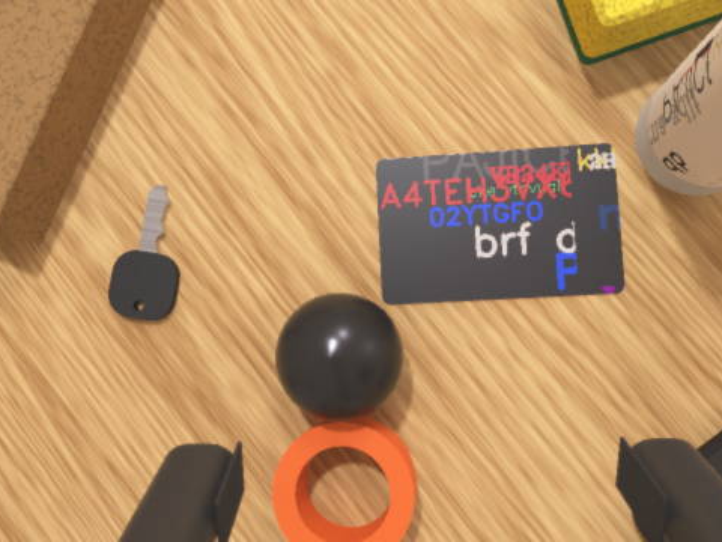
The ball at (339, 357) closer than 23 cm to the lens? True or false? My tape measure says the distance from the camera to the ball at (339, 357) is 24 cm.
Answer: False
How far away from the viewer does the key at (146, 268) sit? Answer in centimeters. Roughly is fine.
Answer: The key at (146, 268) sits 30 cm from the camera.
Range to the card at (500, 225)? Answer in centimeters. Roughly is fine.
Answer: The camera depth at the card at (500, 225) is 29 cm.
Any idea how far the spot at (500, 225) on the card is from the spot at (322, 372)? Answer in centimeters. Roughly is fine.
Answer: Straight-line distance, the spot at (500, 225) on the card to the spot at (322, 372): 10 cm.
